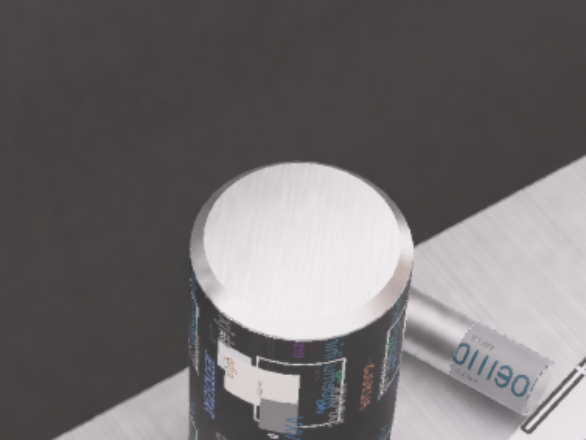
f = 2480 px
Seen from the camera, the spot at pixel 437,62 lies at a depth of 1056mm.
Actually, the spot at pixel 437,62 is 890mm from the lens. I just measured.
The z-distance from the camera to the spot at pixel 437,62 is 890mm.
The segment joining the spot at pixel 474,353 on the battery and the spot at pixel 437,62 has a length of 211mm.
